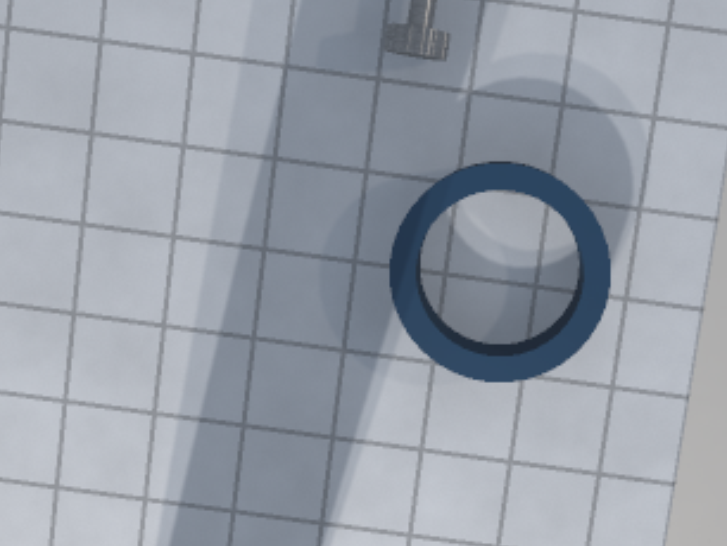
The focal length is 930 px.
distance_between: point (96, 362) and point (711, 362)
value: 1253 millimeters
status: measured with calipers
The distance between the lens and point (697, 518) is 1610 millimeters.
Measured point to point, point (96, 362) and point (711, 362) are 1253 millimeters apart.
